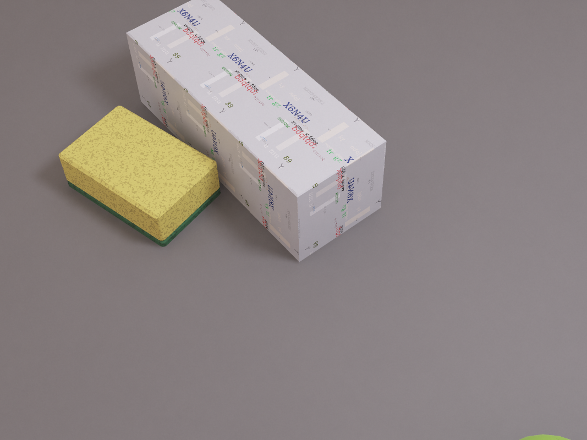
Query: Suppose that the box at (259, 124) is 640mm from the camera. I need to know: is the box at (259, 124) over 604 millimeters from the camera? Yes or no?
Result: yes
